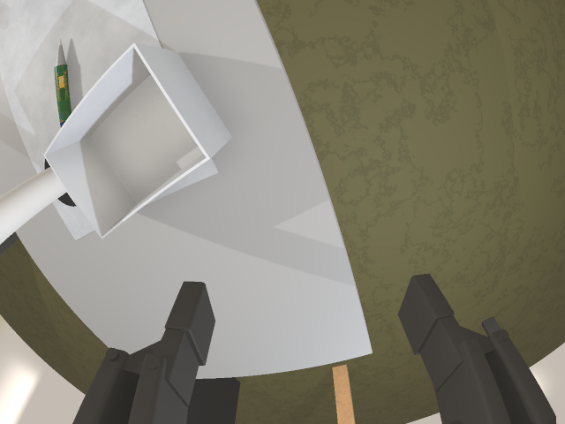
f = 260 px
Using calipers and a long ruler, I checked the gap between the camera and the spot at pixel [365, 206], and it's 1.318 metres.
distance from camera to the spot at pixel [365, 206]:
1.318 metres
